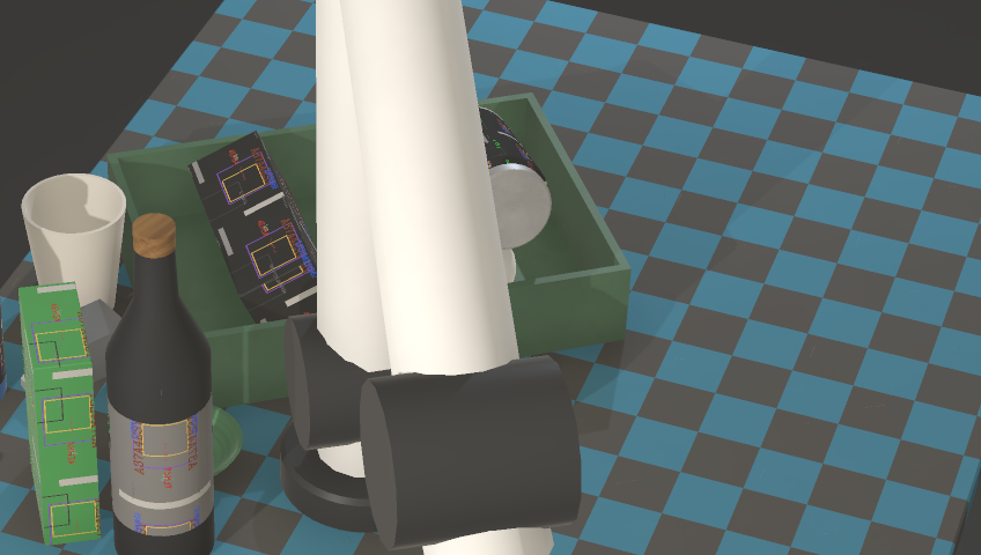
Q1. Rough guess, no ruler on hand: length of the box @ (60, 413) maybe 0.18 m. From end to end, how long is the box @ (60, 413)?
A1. 0.2 m

